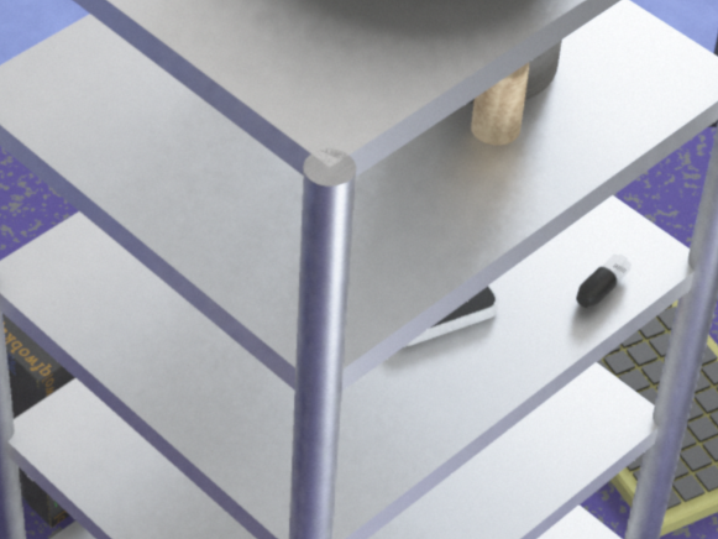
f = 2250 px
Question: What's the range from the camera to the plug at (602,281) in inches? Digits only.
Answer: 49.3

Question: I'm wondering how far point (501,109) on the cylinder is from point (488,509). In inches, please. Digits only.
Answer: 12.1

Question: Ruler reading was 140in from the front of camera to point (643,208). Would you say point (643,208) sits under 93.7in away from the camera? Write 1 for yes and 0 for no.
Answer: 0

